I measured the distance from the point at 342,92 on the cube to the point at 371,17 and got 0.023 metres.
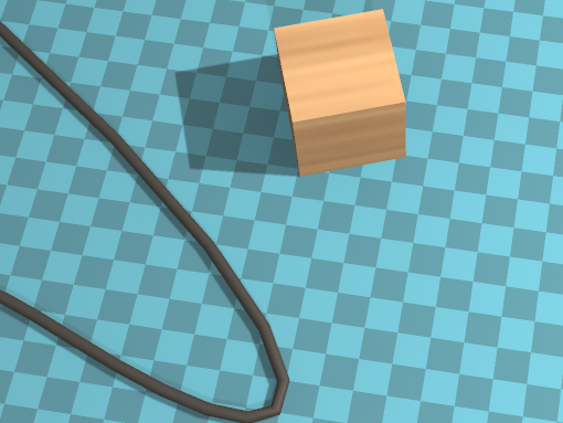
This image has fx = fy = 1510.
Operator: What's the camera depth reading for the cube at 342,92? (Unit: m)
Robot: roughly 0.366 metres
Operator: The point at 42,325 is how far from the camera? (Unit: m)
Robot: roughly 0.373 metres
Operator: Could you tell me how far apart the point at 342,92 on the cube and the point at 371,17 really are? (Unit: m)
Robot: 0.023 metres
